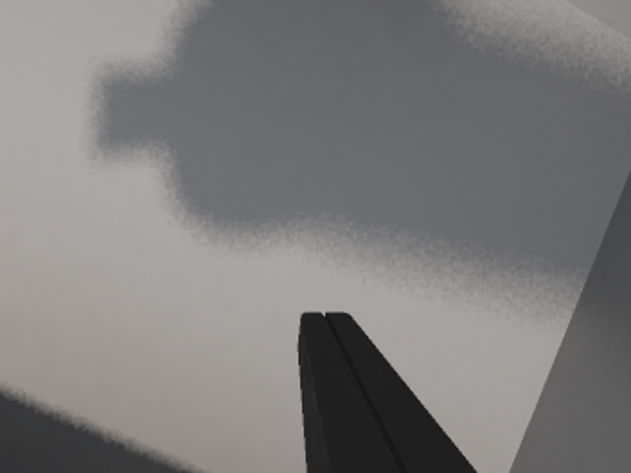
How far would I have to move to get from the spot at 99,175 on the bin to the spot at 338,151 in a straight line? The direct distance between the spot at 99,175 on the bin and the spot at 338,151 works out to 5.7 centimeters.
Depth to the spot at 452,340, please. The distance between the lens and the spot at 452,340 is 23.2 centimeters.
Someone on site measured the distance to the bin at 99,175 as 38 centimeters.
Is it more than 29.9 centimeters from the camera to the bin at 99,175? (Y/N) Y
